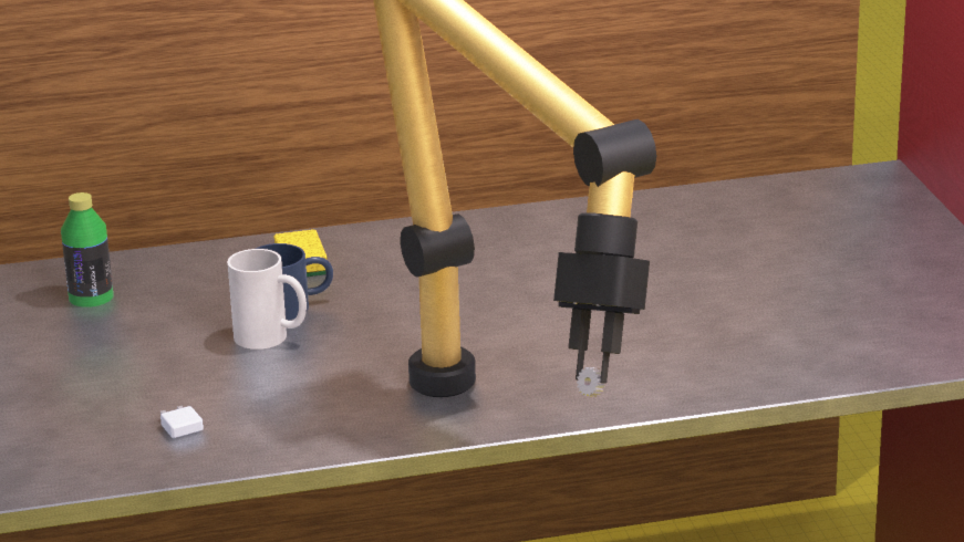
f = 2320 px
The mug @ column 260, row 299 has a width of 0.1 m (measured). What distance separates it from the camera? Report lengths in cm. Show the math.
Actual size ~ 10.0 cm (given)
Endpoints: (230, 301), (304, 295)
Size in pixels = sqrt((304 - 230)**2 + (301 - 295)**2) = 74 px
Distance from the camera = focal length * actual size / size in pixels = 2320 * 10.0 / 74 = 313.5 cm
